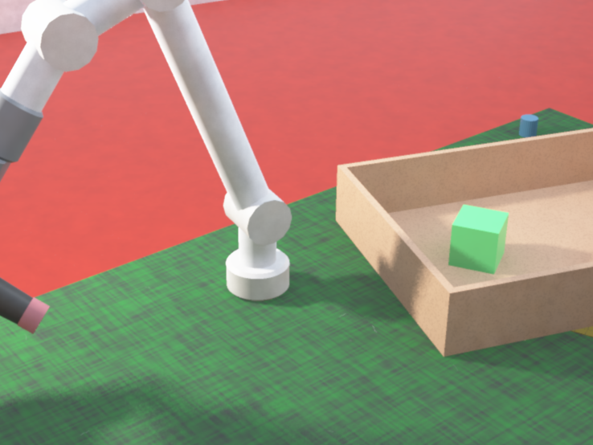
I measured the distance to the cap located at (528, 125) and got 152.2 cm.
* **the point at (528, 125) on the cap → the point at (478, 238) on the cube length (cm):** 39.9
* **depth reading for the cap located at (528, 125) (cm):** 152.2
